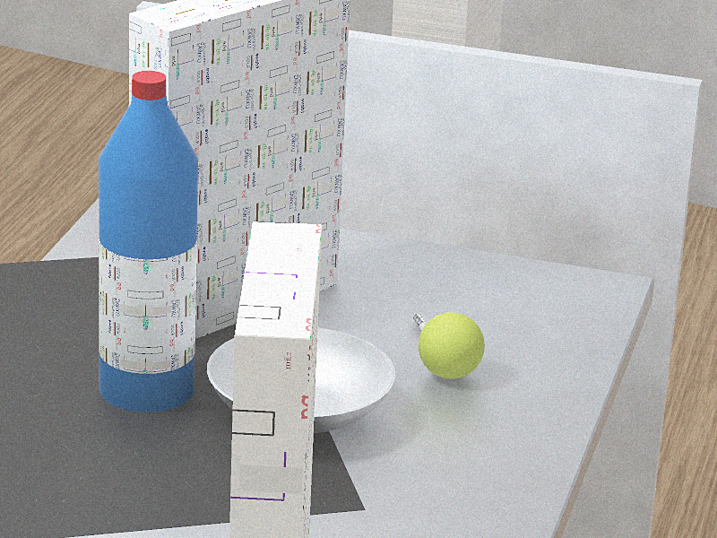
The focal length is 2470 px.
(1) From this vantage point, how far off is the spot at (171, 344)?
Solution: 2.24 metres
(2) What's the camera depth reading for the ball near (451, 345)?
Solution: 2.3 metres
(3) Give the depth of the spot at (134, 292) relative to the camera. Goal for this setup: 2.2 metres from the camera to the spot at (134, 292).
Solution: 2.21 metres
